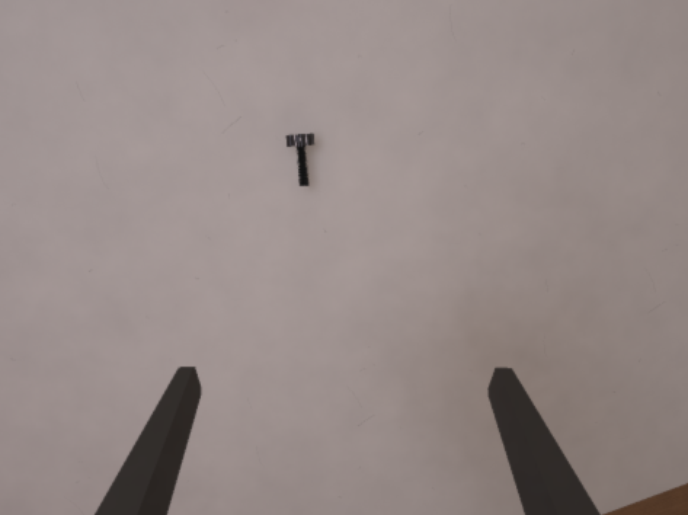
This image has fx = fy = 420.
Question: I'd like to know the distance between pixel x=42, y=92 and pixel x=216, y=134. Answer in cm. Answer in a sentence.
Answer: Taking depth into account, pixel x=42, y=92 and pixel x=216, y=134 are 14.3 centimeters apart.

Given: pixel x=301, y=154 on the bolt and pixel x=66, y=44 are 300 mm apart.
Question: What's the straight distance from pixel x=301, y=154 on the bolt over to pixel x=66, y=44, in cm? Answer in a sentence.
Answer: The straight-line distance between pixel x=301, y=154 on the bolt and pixel x=66, y=44 is 30 centimeters.

